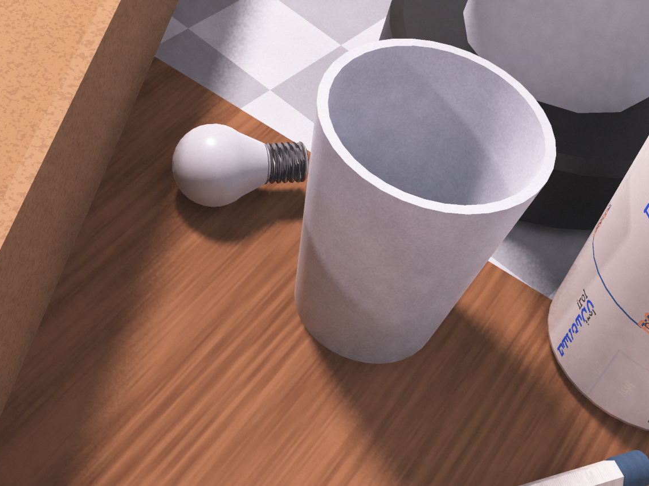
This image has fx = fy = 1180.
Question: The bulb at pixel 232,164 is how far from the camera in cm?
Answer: Depth: 37.3 cm.

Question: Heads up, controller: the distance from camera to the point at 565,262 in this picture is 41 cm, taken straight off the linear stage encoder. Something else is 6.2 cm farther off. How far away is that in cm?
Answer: It works out to 47.2 cm.

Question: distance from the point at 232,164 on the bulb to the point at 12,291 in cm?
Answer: It comes to 10 cm.

